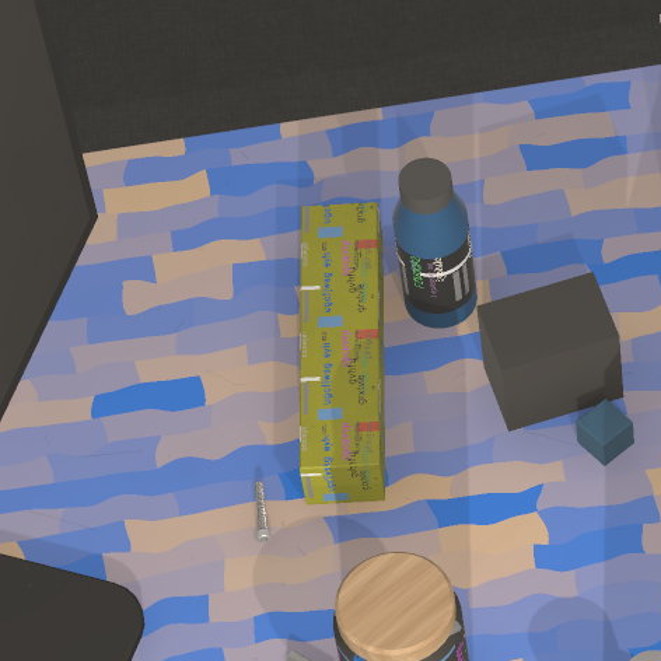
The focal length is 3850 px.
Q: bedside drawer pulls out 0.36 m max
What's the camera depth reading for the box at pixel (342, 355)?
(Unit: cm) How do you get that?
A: Real size ≈ 4.7 cm
Edges: (300, 353), (383, 353)
Size in pixels = 383 - 300 = 83 px
Distance from the camera = focal length × real size / size in pixels = 3850 × 4.7 / 83 = 218.0 cm
